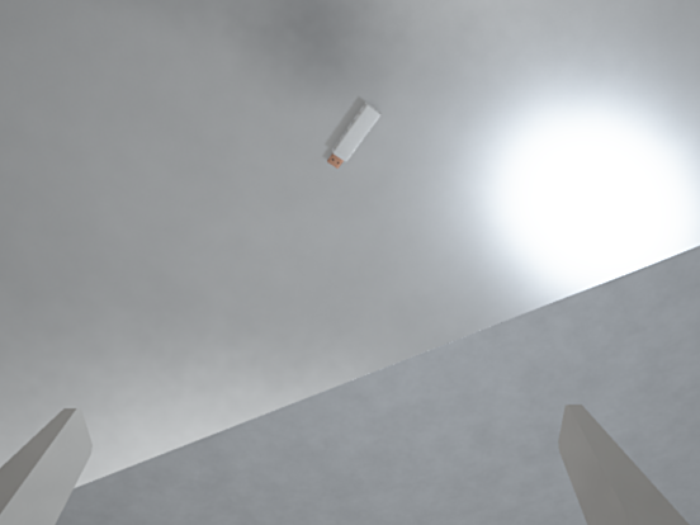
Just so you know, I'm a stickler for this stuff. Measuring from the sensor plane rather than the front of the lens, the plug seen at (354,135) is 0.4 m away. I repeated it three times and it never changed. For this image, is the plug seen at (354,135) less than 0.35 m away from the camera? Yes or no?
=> no
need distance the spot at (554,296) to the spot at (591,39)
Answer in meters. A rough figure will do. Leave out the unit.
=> 0.22
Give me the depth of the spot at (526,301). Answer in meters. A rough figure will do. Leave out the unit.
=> 0.49
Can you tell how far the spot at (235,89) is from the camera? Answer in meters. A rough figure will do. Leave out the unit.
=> 0.39
